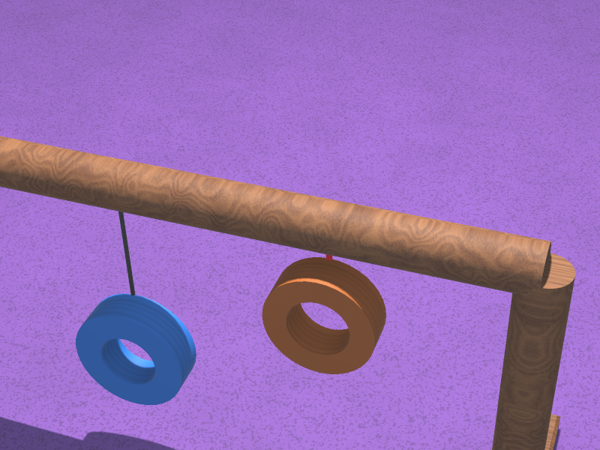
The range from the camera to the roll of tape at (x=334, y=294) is 47.6 cm.
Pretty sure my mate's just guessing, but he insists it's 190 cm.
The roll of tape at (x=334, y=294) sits 47.6 cm from the camera.
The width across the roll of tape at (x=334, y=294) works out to 5.4 cm.
